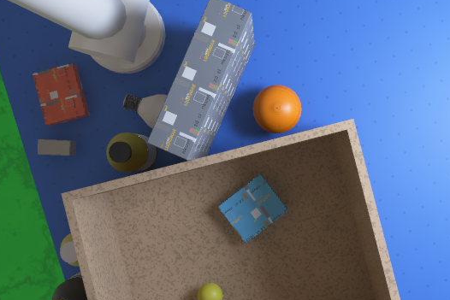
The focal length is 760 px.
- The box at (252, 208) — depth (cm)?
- 119.9 centimetres.
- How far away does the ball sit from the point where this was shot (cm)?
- 118.5 centimetres.
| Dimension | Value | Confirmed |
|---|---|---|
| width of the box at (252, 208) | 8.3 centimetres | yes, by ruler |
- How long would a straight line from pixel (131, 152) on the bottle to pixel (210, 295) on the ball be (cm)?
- 27.1 centimetres.
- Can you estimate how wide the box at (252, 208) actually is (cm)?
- 8.3 centimetres.
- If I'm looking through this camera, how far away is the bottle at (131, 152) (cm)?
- 106.8 centimetres.
